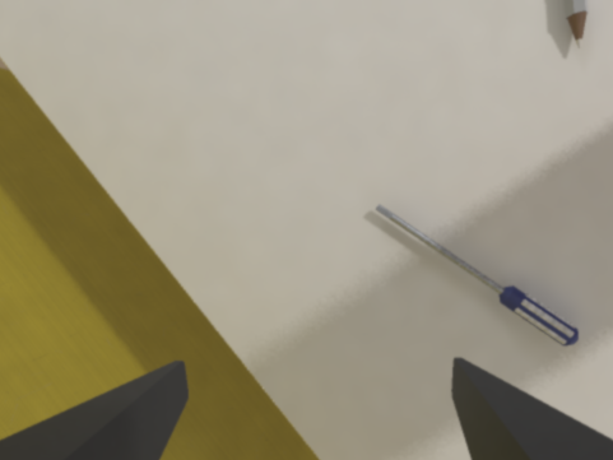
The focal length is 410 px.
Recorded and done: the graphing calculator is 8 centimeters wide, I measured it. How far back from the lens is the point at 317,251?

Around 25.1 centimeters

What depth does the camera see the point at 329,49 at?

Around 23.9 centimeters

